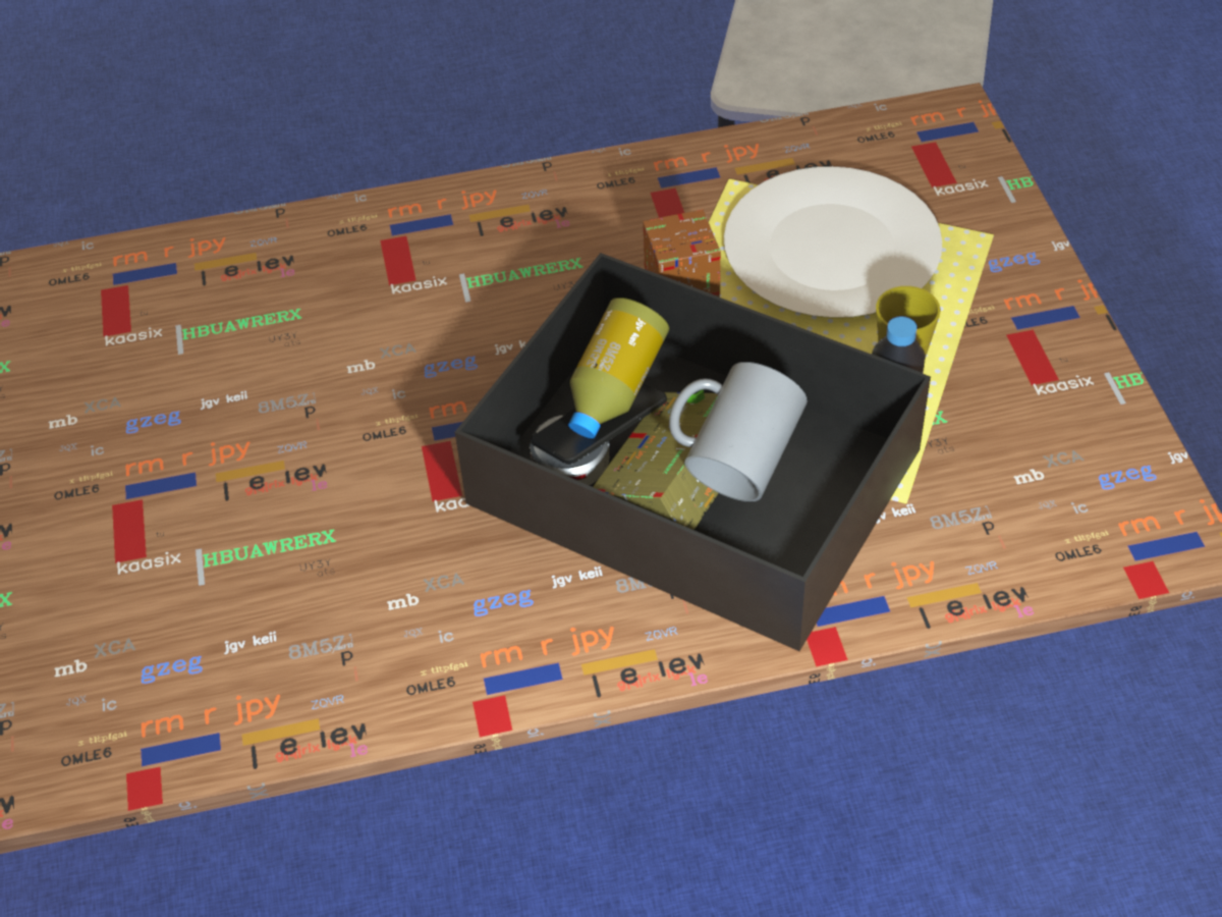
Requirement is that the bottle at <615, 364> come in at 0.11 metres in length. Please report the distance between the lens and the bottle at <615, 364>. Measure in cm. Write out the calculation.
Physical size: about 15.2 cm
Endpoints: (580, 433), (644, 305)
Size in the image = sqrt((644 - 580)^2 + (433 - 305)^2) = 143 px
Focal length: about 1790 px
Distance = focal length * physical size / size in the image = 1790 * 15.2 / 143 = 190.3 cm
